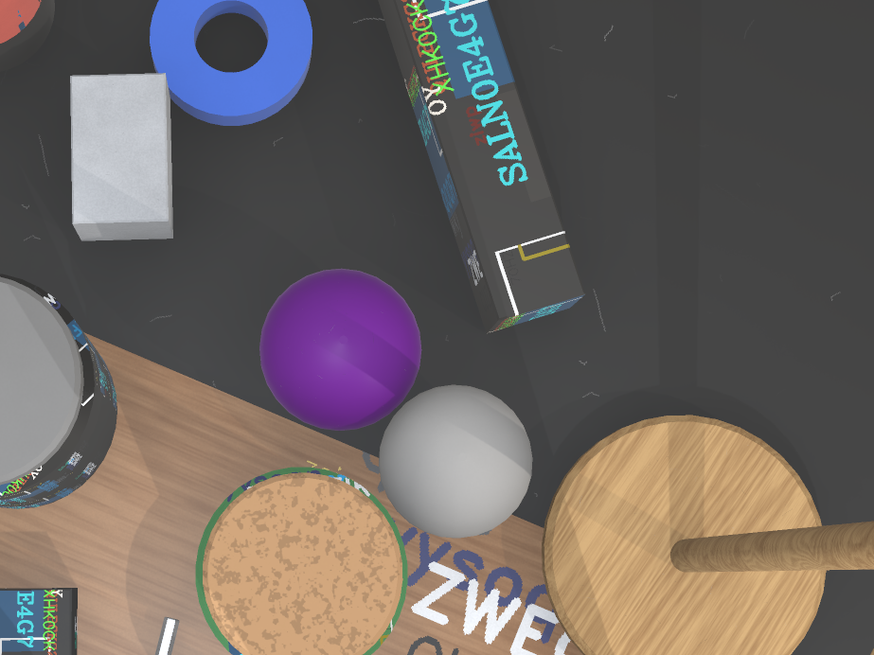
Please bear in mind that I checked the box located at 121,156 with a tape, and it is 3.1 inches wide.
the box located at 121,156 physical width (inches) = 3.1
